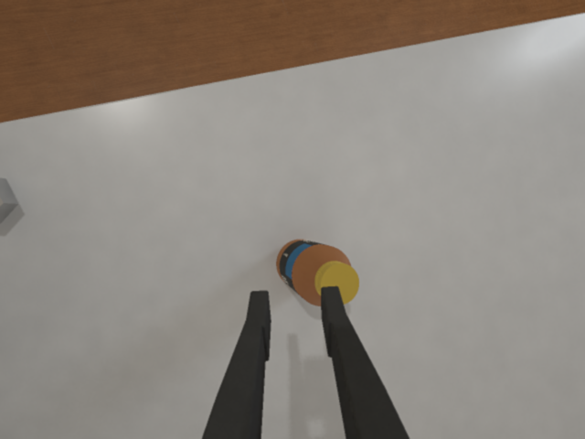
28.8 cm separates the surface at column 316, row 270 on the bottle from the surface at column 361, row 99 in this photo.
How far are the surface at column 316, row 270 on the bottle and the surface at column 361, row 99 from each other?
In the real scene, the surface at column 316, row 270 on the bottle and the surface at column 361, row 99 are separated by 28.8 cm, point to point.
